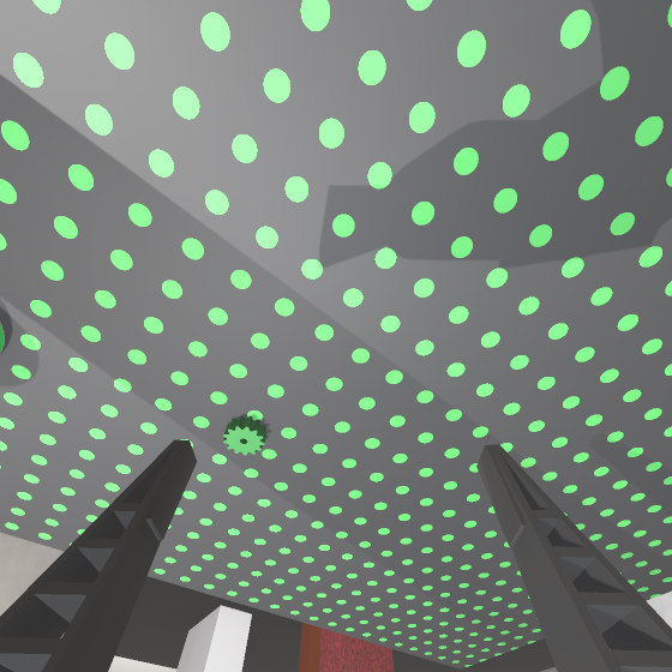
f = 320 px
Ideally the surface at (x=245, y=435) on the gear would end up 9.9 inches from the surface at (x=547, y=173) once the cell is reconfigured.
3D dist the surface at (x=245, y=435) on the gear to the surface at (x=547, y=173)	11.9 inches
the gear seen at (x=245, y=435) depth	11.5 inches
